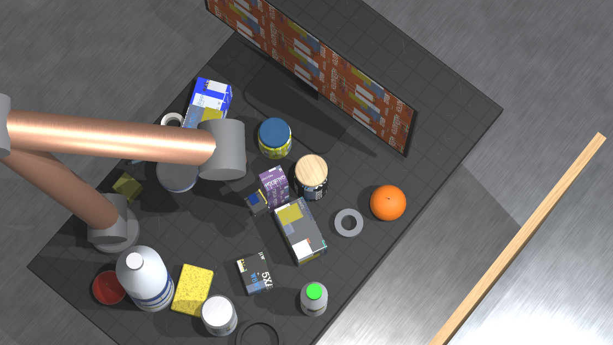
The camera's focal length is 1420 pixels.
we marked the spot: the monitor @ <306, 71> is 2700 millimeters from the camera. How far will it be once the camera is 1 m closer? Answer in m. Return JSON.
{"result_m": 1.7}
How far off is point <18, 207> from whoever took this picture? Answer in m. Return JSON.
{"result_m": 3.55}
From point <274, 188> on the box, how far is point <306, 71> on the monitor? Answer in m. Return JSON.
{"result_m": 0.24}
